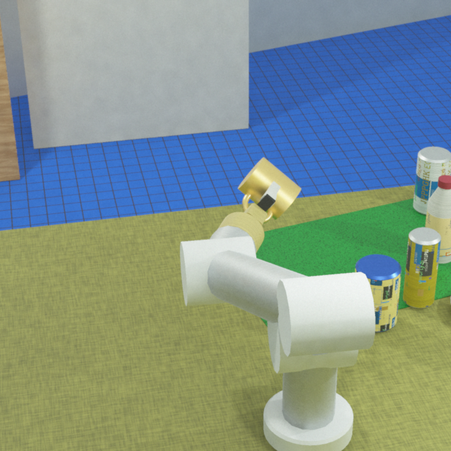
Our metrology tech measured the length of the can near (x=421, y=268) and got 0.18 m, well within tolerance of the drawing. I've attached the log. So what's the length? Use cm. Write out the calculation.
Physical size = 18.0 cm, as given
Answer: 18.0 cm
